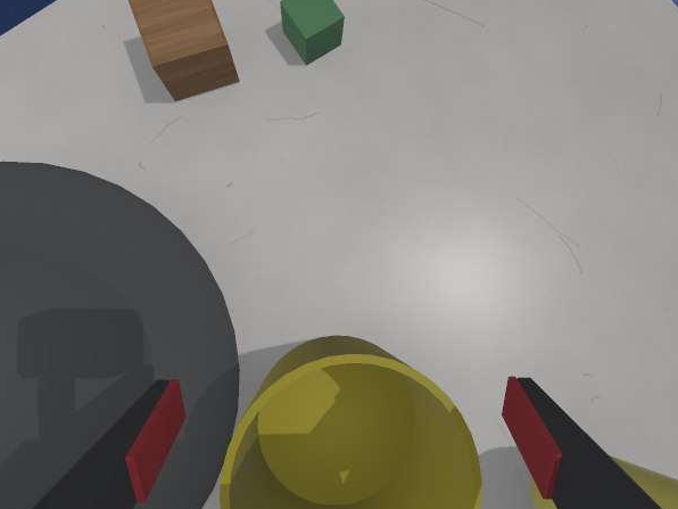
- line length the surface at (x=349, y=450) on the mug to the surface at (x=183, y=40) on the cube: 21cm.
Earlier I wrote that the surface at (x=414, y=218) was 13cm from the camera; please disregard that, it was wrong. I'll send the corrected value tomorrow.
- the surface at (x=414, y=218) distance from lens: 23cm.
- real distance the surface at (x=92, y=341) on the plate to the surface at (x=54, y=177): 8cm.
